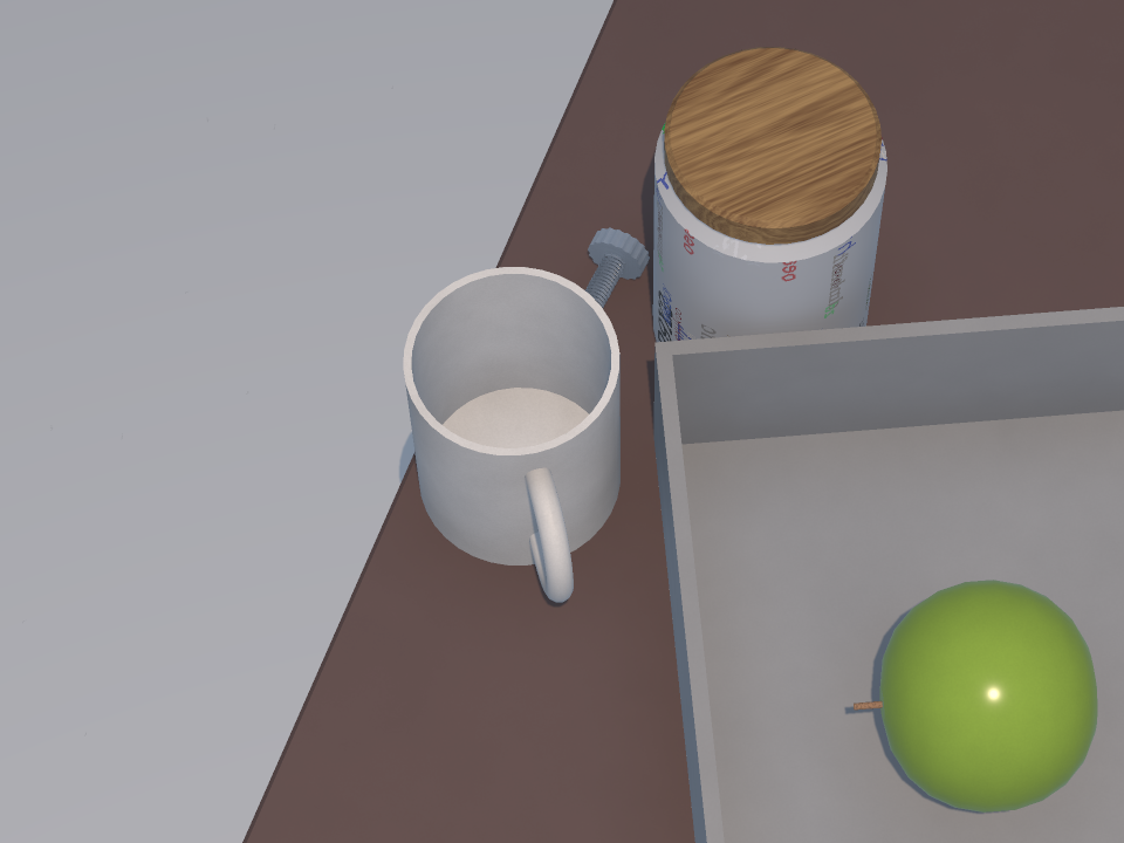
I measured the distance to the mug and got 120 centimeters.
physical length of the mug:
11.9 centimeters.
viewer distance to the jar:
108 centimeters.
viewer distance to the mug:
120 centimeters.
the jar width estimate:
8.3 centimeters.
